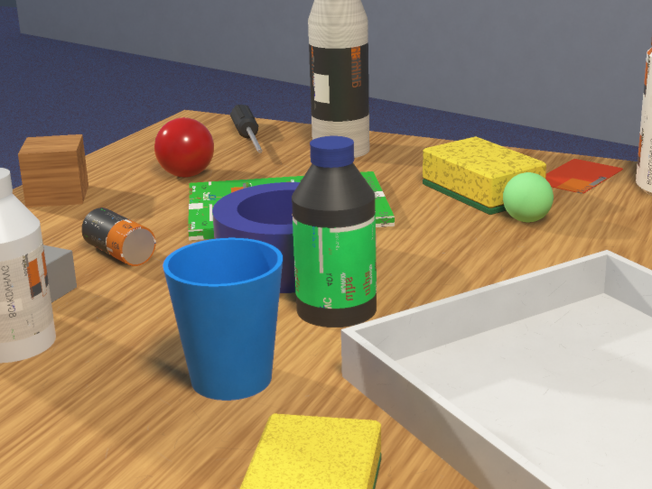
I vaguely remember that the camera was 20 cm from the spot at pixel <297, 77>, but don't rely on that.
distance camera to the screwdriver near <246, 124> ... 115 cm.
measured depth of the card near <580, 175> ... 101.7 cm.
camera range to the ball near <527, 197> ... 88.7 cm.
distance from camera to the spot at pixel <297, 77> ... 475.3 cm.
